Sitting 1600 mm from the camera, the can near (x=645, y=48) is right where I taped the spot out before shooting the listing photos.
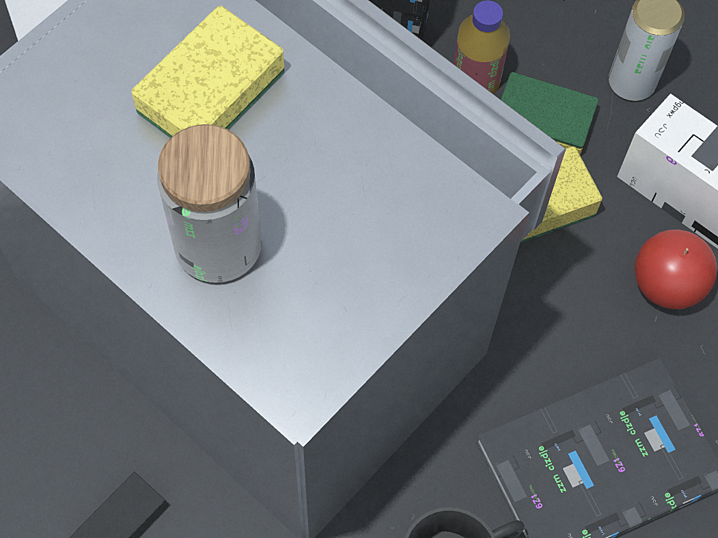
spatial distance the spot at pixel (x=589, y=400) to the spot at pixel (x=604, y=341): 88 mm
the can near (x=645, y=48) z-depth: 1600 mm
